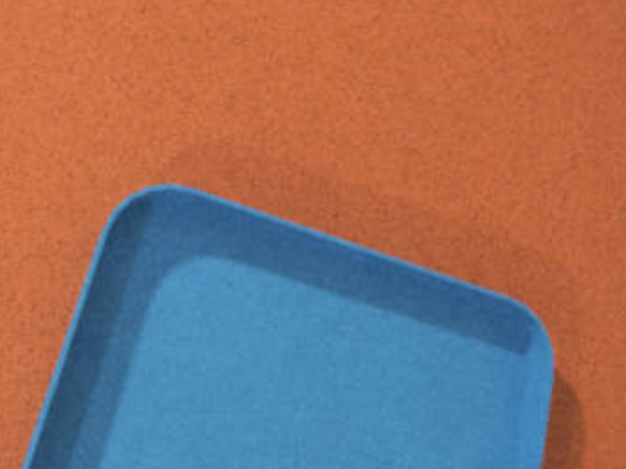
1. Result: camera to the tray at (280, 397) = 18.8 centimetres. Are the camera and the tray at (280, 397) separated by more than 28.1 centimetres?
No
